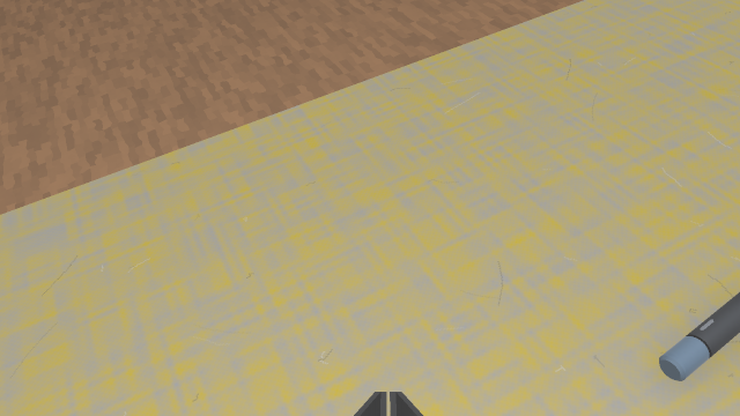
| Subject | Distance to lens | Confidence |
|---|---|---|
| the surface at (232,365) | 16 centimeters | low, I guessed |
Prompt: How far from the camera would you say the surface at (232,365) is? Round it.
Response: Its depth is about 21 centimeters.

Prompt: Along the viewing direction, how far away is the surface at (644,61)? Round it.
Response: Around 32 centimeters.

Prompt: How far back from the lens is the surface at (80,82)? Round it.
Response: Close to 223 centimeters.

